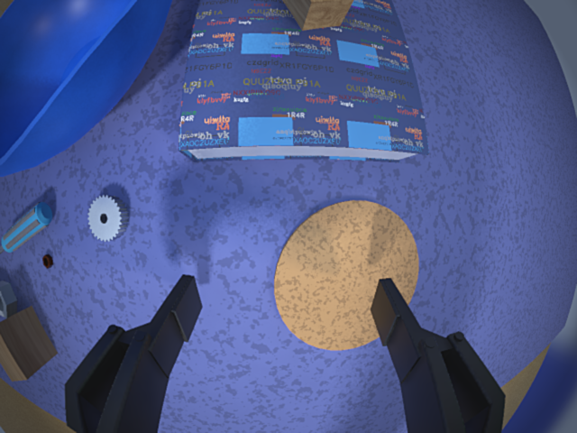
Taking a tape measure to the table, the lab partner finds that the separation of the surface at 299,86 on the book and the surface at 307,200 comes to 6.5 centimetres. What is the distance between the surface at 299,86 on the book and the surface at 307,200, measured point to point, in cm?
The answer is 6.5 centimetres.
